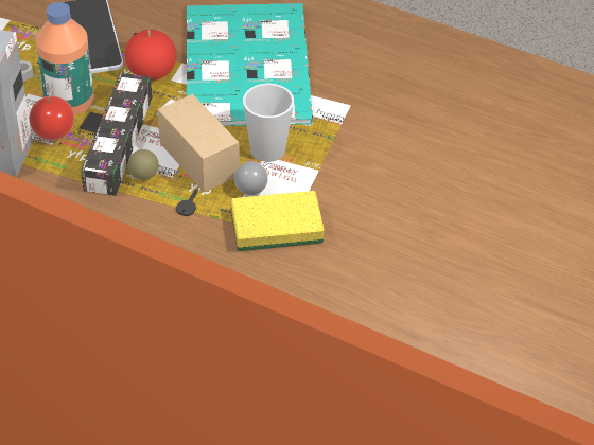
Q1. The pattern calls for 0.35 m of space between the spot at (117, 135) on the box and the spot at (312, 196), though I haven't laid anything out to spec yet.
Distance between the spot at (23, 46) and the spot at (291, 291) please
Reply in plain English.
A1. They're about 0.59 m apart.

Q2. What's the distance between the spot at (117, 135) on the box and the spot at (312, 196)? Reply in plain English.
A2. Estimated: 0.27 m.

